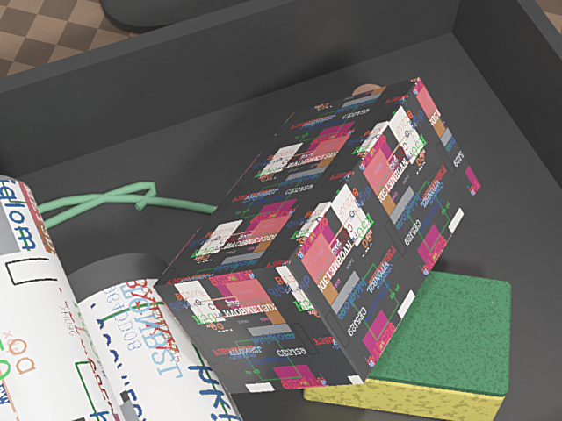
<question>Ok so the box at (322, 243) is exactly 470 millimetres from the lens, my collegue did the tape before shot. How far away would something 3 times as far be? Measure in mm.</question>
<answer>1410 millimetres</answer>
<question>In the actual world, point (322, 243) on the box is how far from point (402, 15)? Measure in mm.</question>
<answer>about 253 millimetres</answer>
